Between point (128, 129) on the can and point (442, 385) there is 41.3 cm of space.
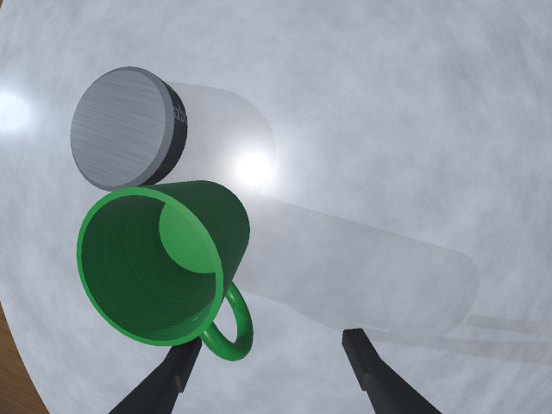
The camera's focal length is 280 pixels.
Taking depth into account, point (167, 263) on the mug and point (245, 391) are 15.9 cm apart.
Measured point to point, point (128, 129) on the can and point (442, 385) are 41.3 cm apart.
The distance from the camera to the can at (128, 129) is 18.1 cm.
